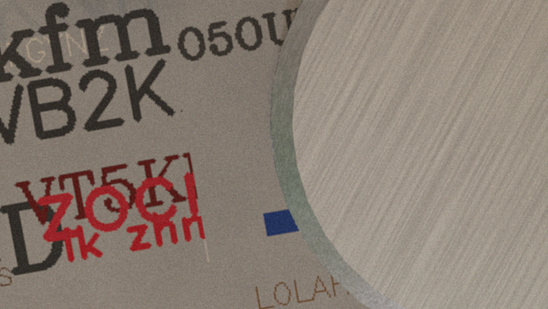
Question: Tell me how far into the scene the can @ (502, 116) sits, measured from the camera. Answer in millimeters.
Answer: 214 millimetres

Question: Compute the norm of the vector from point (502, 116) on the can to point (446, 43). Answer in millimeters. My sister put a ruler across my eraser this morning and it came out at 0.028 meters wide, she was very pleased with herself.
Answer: 16 millimetres

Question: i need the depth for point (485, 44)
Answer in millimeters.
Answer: 213 millimetres

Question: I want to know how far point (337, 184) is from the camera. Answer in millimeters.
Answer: 215 millimetres

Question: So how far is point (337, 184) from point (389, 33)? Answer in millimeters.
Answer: 29 millimetres

